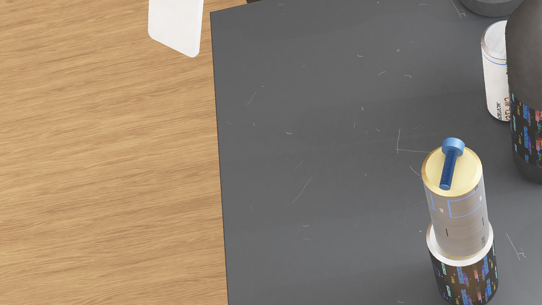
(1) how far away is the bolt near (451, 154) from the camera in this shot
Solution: 0.851 m
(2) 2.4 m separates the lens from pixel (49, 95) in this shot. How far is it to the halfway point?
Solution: 1.2 m
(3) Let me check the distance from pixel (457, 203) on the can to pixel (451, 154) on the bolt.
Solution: 0.046 m
